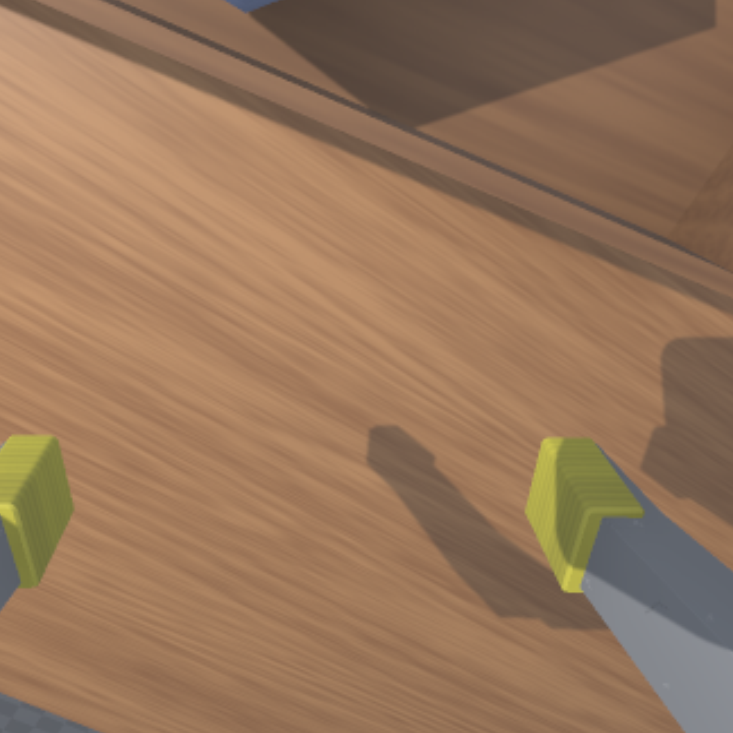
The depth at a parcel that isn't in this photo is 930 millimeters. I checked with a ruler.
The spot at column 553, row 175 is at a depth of 178 millimeters.
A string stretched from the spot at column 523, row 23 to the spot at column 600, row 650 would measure 256 millimeters.
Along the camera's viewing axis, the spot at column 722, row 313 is 207 millimeters out.
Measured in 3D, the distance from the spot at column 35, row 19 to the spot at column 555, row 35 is 139 millimeters.
